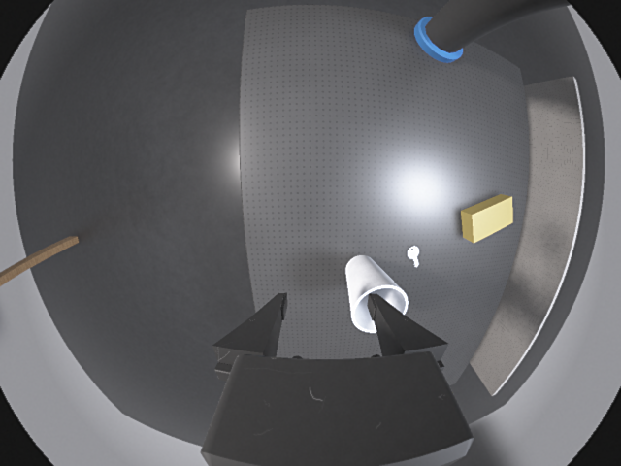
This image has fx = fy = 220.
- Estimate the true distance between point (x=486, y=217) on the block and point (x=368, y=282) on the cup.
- About 24.7 cm.
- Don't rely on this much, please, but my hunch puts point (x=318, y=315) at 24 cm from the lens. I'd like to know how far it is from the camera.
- About 35.8 cm.
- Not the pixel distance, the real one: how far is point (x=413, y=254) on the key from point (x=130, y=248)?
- About 155.9 cm.
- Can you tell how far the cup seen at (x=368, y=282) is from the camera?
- About 23.6 cm.
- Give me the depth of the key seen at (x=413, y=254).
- About 32.3 cm.
